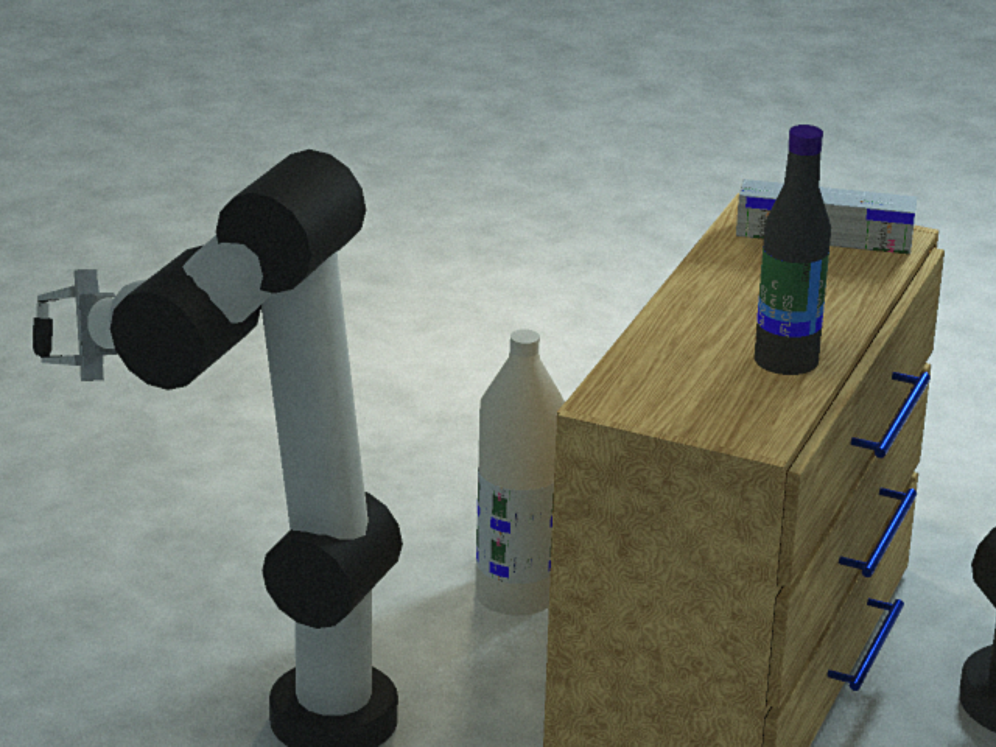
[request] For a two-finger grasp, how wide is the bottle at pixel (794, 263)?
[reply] Around 0.06 m across.
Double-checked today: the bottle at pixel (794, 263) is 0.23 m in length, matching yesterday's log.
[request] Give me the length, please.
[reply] It's 0.23 m long.
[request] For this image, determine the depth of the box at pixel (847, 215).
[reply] Depth: 2.64 m.
